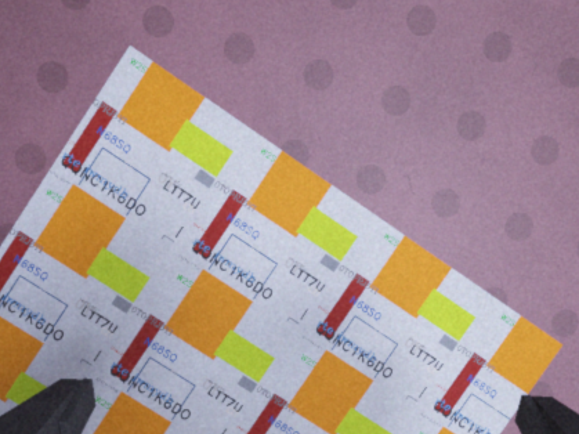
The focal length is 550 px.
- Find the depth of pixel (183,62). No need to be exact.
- I'd estimate 22 cm.
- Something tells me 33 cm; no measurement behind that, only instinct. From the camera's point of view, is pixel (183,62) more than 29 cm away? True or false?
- False
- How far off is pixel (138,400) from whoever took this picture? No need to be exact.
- Close to 22 cm.
